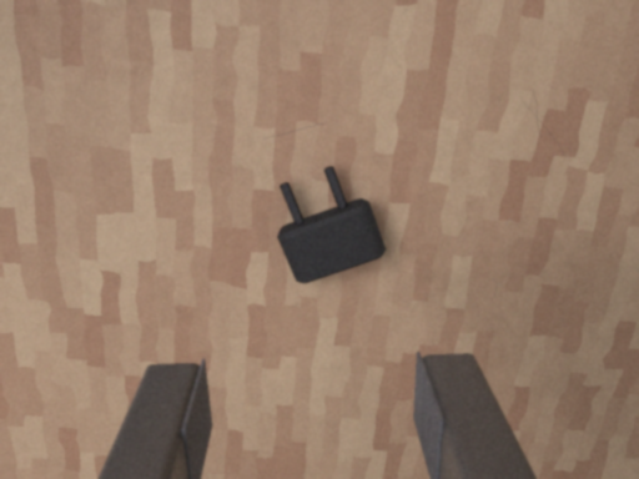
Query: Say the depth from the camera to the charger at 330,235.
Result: 22.5 cm
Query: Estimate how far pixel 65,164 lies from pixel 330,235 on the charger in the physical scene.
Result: 11.1 cm
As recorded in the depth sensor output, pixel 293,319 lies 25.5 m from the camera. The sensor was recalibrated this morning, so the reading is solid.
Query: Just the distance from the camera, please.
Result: It looks closer to 25.5 cm, so I'd double-check that 25.5 m.
